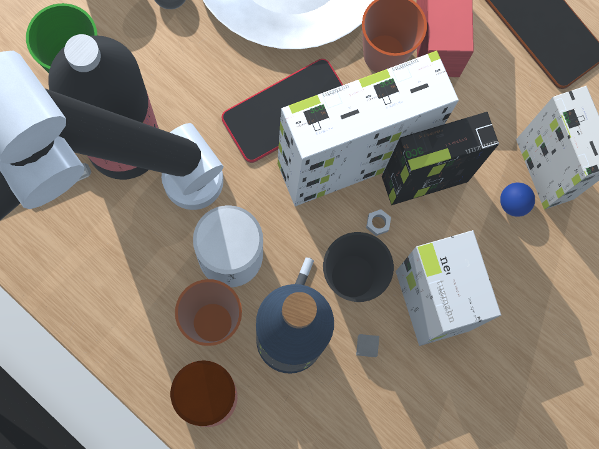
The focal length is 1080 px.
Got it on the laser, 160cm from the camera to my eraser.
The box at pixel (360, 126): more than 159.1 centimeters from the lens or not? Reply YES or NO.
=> NO.
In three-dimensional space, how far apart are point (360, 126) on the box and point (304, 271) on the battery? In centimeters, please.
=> 24.2 centimeters.
